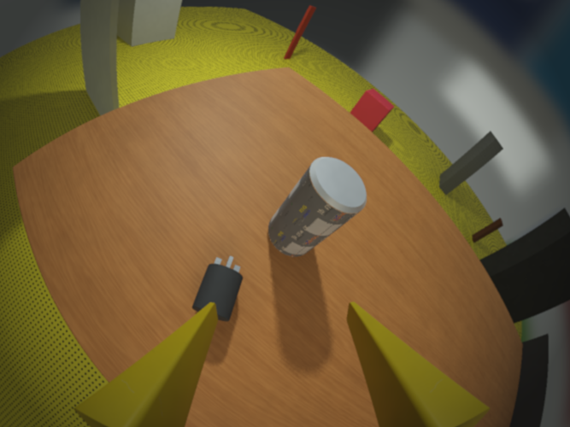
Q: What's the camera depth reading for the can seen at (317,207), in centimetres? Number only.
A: 20
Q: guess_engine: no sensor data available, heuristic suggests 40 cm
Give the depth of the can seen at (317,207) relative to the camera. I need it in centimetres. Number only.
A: 20
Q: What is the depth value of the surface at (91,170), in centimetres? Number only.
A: 23
